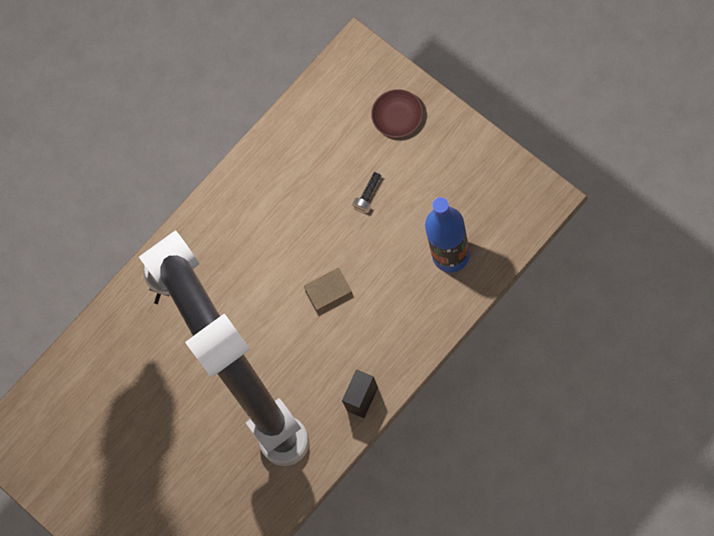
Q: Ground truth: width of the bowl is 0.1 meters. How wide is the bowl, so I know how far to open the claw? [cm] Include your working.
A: Physical size = 10.0 cm (given)
So the width is 10.0 cm.
